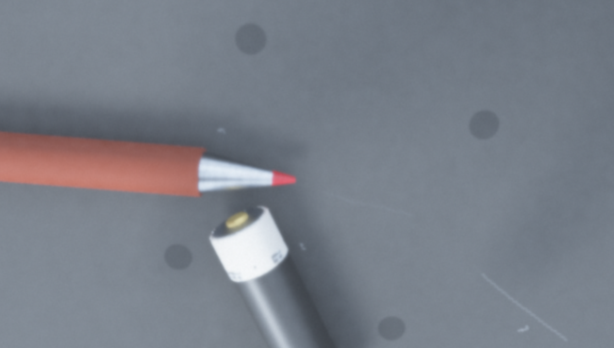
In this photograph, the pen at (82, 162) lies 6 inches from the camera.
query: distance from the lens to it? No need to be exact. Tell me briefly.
The camera depth at the pen at (82, 162) is 6 inches.
